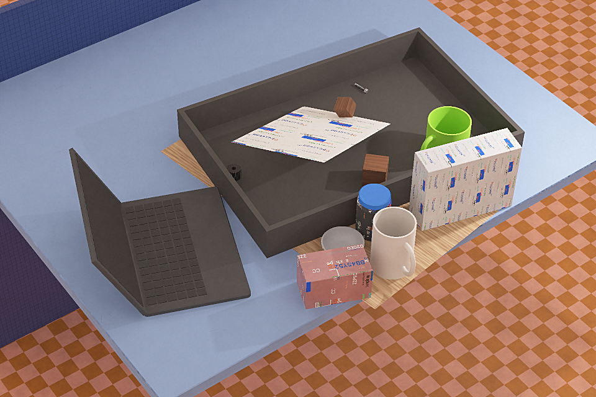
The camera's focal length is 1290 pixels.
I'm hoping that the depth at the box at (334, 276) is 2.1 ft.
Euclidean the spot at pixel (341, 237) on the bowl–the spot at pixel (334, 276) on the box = 0.6 ft
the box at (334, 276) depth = 7.7 ft
